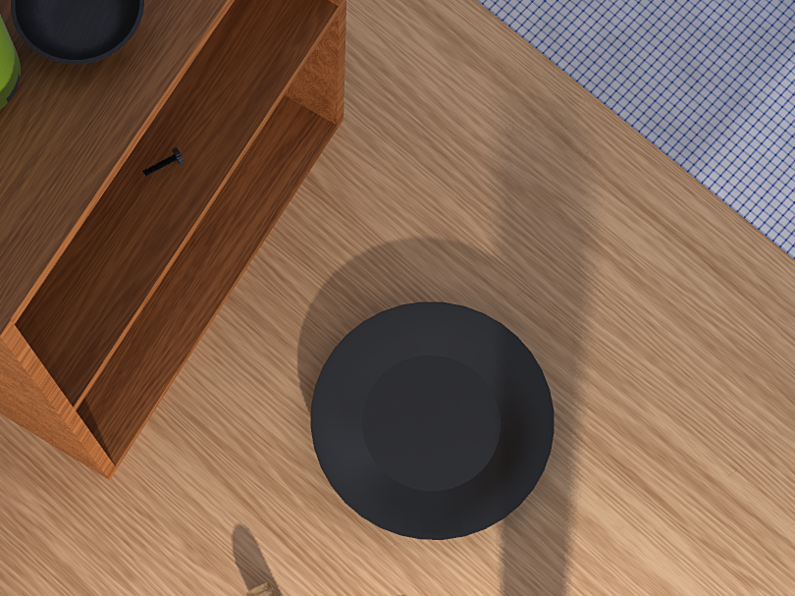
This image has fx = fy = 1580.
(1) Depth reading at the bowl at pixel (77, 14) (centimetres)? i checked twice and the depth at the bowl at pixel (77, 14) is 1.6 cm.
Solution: I think there's been a mix-up: it looks like 106.7 cm, not 1.6 cm.
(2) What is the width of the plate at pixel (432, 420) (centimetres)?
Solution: 23.6 cm.
